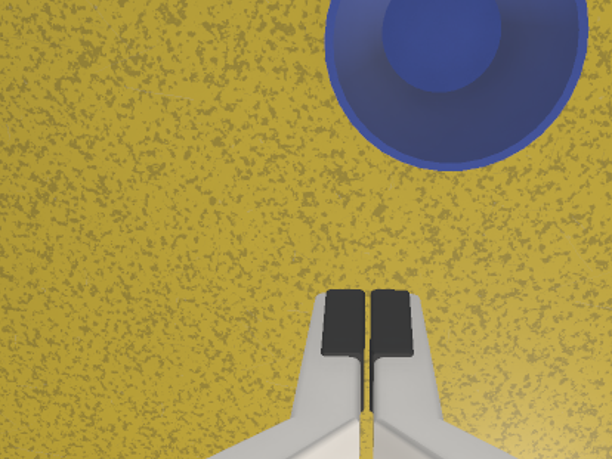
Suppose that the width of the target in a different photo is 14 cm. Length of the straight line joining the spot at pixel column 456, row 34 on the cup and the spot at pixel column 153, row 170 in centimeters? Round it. About 17 cm
